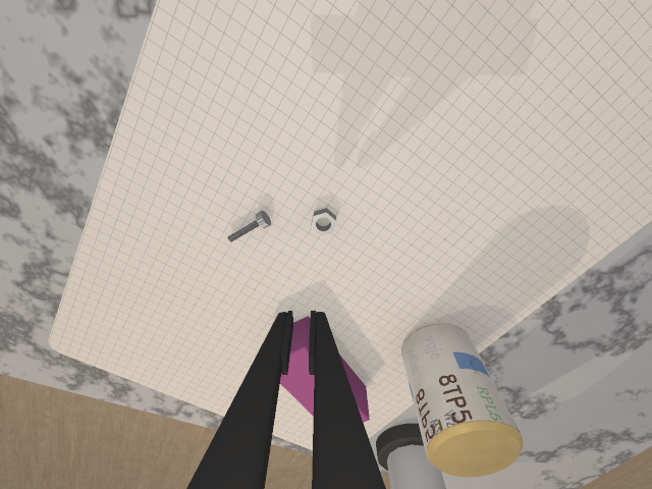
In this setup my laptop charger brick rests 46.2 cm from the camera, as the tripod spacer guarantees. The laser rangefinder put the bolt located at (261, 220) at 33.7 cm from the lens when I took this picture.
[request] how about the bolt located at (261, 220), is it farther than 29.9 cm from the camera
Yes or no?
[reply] Yes
